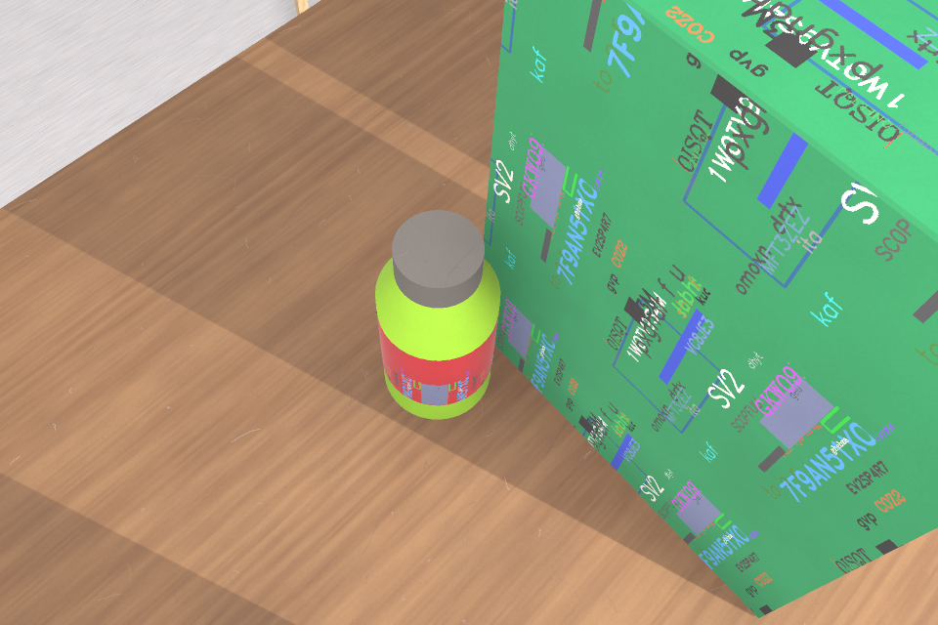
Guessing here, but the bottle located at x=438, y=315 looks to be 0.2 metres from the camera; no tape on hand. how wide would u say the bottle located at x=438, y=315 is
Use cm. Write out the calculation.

Depth ≈ 29.7 cm
Opposite edges: (377, 314), (497, 314)
Size in pixels = 497 - 377 = 120 px
Focal length ≈ 860 px
Physical size = depth * size in pixels / focal length = 29.7 * 120 / 860 = 4.1 cm
